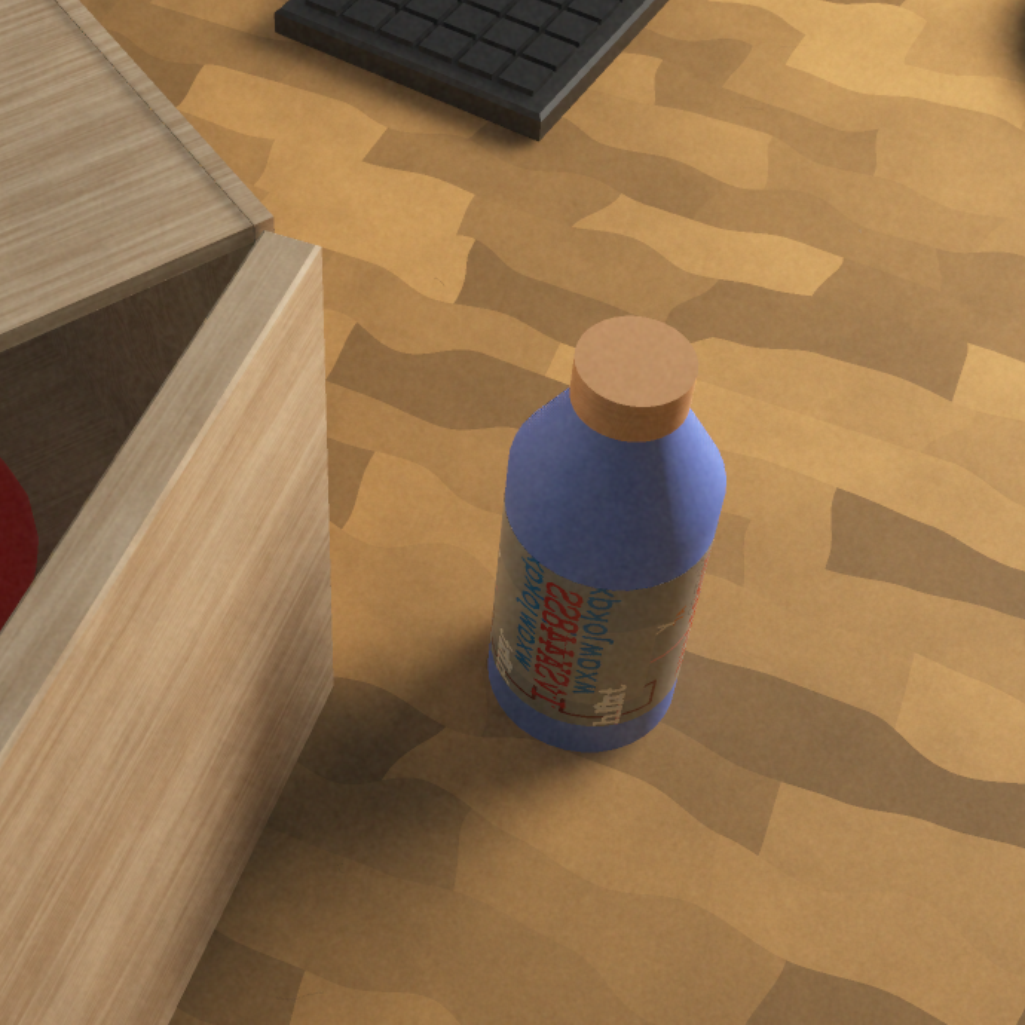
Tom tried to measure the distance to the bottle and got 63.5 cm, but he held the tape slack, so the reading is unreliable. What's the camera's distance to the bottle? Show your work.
Physical span ≈ 5.4 cm
Opposite edges: (504, 508), (707, 559)
Apparent span = √((707 - 504)² + (559 - 508)²) = 209 px
Focal length ≈ 1680 px
Depth = focal length · physical span / apparent span = 1680 · 5.4 / 209 = 43.4 cm
